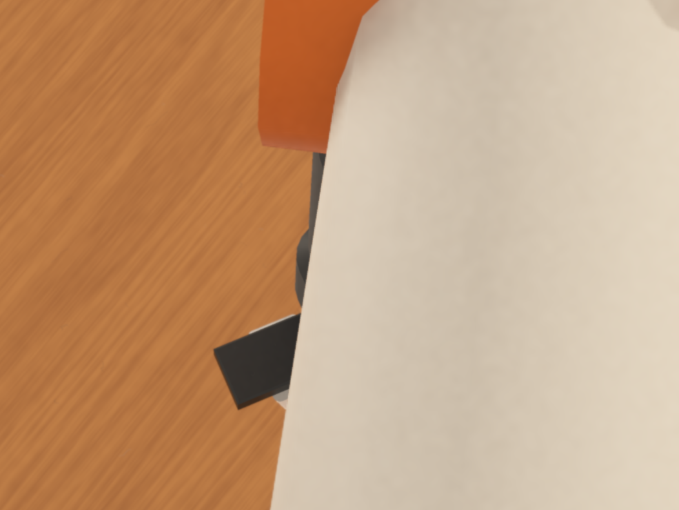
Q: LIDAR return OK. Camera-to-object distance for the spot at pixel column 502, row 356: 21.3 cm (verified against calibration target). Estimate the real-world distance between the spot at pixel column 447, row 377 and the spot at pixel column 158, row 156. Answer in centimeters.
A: 132.2
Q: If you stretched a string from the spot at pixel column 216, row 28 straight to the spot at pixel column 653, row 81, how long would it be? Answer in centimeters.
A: 133.2
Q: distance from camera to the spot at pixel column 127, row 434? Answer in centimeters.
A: 145.5
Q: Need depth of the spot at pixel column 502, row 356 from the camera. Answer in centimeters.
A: 21.3
